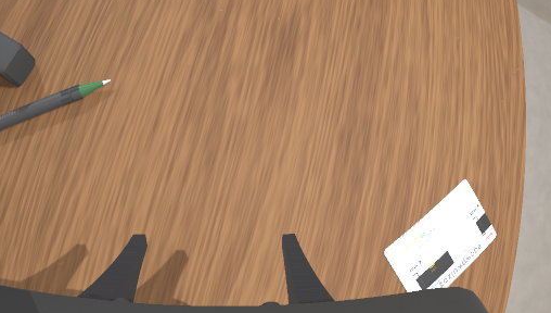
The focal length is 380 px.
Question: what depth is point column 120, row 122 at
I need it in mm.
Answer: 232 millimeters.

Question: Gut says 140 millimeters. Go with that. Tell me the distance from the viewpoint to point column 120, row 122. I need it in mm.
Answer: 232 millimeters.

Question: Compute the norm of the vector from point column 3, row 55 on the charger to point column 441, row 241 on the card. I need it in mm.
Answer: 320 millimeters.

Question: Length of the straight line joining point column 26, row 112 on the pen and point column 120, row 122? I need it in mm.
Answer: 66 millimeters.

